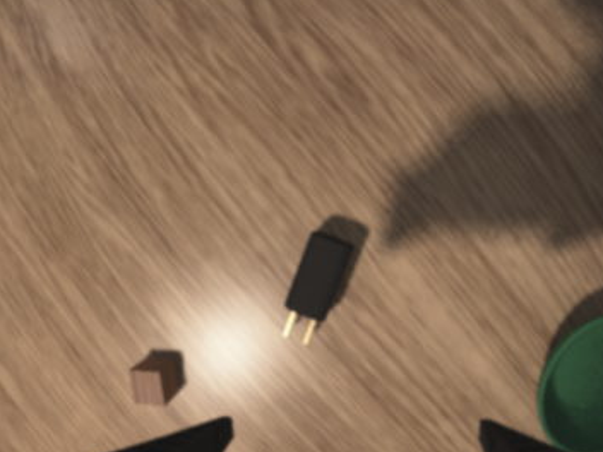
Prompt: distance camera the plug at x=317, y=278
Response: Around 24.6 cm.

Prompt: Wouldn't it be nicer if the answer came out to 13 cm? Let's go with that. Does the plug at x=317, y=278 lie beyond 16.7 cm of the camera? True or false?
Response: True.

